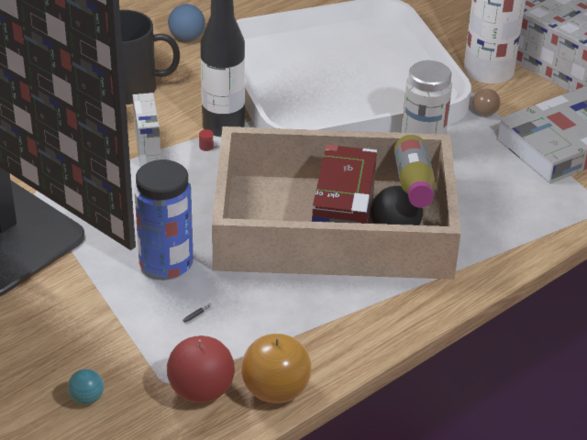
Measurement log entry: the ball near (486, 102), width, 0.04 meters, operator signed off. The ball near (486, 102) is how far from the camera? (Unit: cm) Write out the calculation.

True size ≈ 4.0 cm (given)
Edge pixels: (476, 111), (495, 93)
Size in the image = √((495 - 476)² + (111 - 93)²) = 26 px
Focal length ≈ 1350 px
Depth = focal length · true size / size in the image = 1350 · 4.0 / 26 = 207.7 cm
